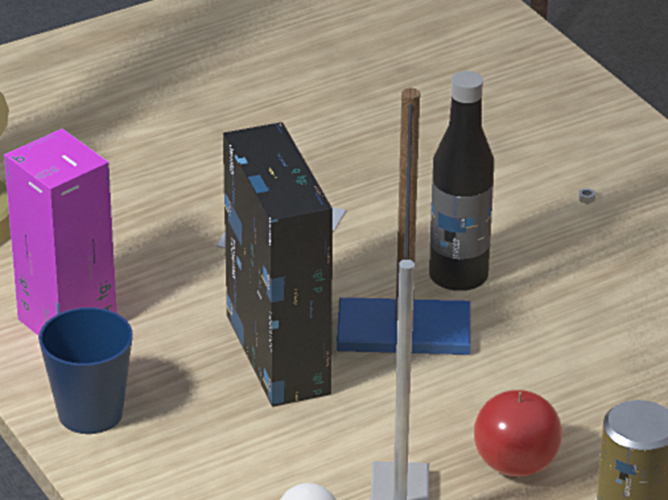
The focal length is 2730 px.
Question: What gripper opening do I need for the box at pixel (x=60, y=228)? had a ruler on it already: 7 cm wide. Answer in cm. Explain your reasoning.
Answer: Real span = 7.0 cm, as given
There's nothing to calculate: the width is 7.0 cm.
